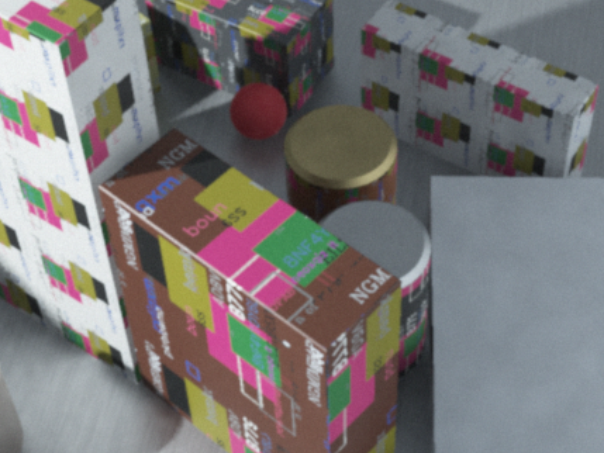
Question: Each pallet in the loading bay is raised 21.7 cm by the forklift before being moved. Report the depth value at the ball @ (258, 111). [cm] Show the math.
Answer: Real size: about 4.1 cm
Edges: (230, 111), (285, 111)
Apparent size = 285 - 230 = 55 px
Focal length: about 1360 px
Distance from the camera = focal length * real size / apparent size = 1360 * 4.1 / 55 = 101.4 cm
